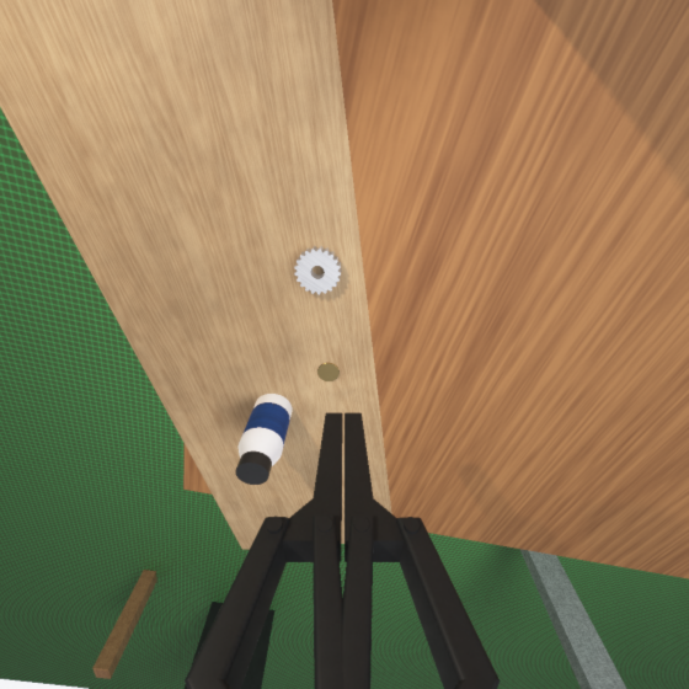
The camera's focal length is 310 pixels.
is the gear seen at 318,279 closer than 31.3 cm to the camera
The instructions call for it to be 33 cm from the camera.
yep

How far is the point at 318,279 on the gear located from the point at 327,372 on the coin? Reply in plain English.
The direct distance between the point at 318,279 on the gear and the point at 327,372 on the coin works out to 10.4 cm.

